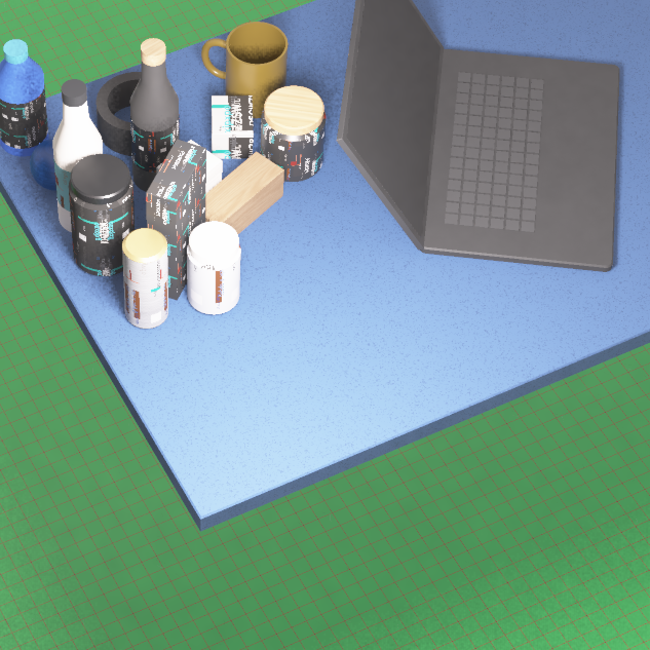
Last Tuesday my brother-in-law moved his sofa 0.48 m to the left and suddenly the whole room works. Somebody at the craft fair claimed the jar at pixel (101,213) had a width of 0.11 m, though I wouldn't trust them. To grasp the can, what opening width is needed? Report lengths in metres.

0.05

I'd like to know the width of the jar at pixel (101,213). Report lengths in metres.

0.08

